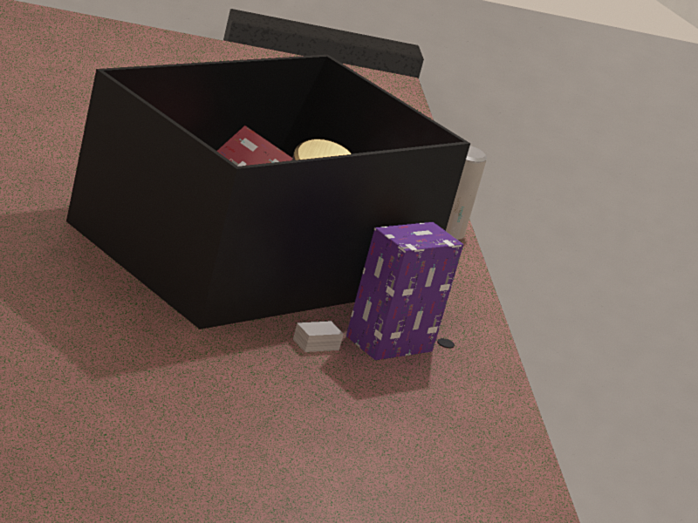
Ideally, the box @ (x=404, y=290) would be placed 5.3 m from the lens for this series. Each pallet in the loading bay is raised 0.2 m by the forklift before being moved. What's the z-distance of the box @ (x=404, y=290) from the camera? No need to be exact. approximately 2.5 m
